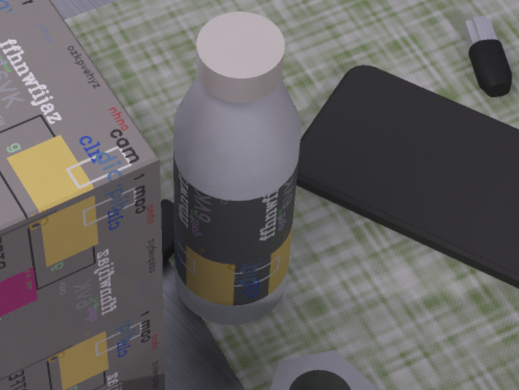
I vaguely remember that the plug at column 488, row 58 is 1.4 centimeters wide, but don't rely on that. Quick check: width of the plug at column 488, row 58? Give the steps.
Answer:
Distance from the camera: about 71.2 cm
Opposite edges: (471, 62), (503, 51)
Apparent span = sqrt((503 - 471)^2 + (62 - 51)^2) = 34 px
Focal length: about 1590 px
Real span = distance from the camera * apparent span / focal length = 71.2 * 34 / 1590 = 1.5 cm
